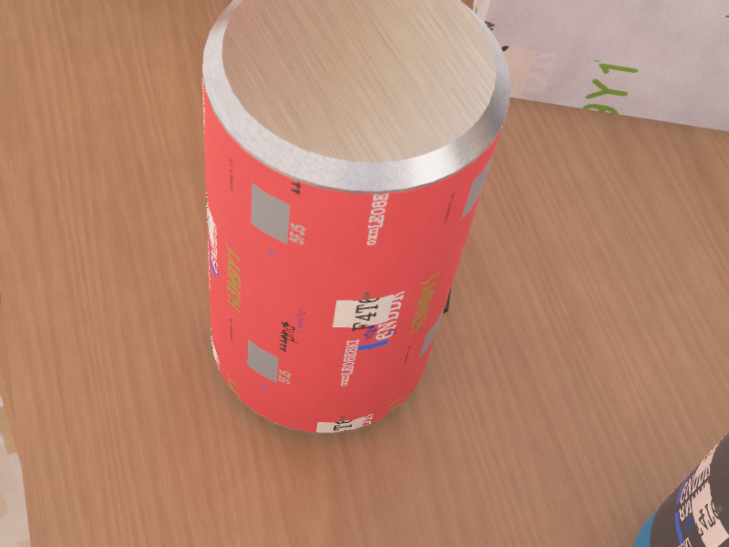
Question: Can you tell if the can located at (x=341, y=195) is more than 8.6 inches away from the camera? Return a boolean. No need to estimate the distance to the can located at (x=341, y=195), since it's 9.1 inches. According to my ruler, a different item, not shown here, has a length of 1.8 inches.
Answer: true

